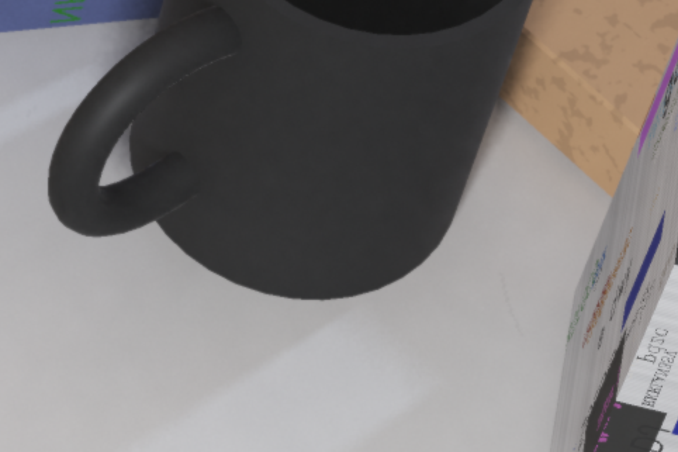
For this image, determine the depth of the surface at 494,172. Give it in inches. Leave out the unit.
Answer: 41.3
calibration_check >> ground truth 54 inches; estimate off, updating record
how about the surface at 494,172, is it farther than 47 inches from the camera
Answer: yes
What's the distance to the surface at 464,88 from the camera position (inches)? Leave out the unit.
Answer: 50.2
